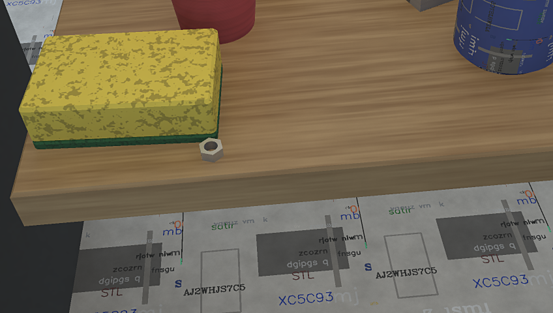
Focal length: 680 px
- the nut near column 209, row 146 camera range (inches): 15.8
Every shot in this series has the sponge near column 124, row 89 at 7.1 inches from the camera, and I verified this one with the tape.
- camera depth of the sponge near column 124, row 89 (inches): 7.1
